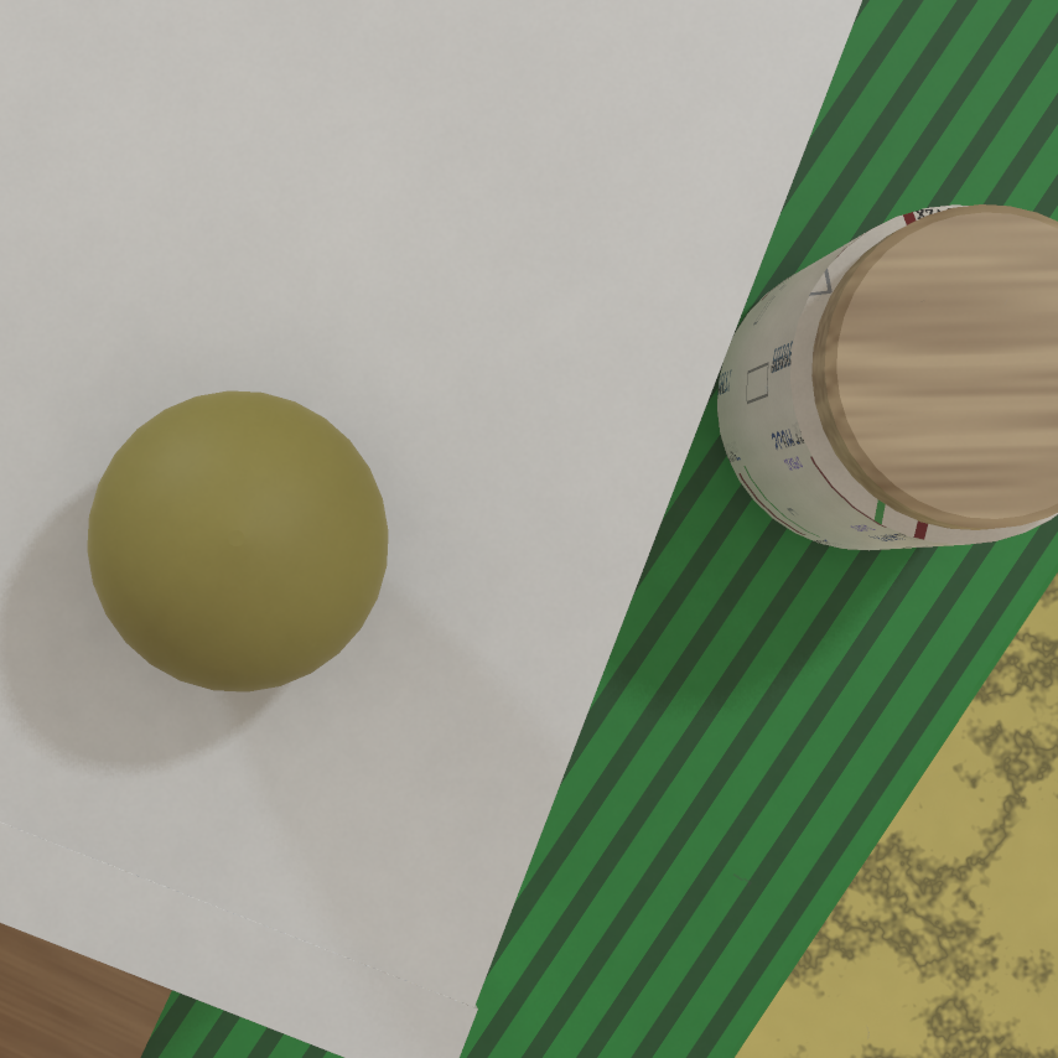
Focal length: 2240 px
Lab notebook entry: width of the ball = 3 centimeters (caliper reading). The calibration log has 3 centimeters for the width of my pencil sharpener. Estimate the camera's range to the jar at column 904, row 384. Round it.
37 centimeters

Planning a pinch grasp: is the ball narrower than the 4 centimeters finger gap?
Yep

